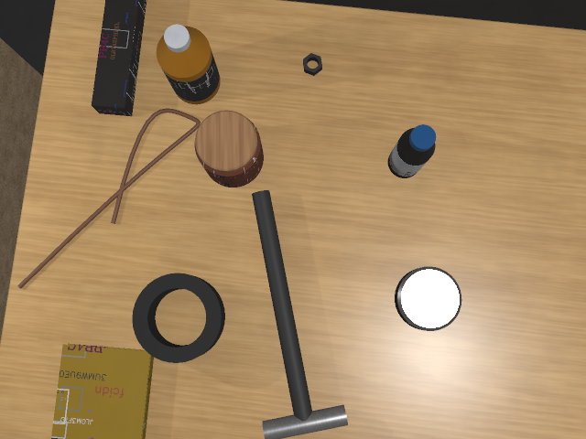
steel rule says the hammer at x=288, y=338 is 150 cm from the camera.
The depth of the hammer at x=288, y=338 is 150 cm.
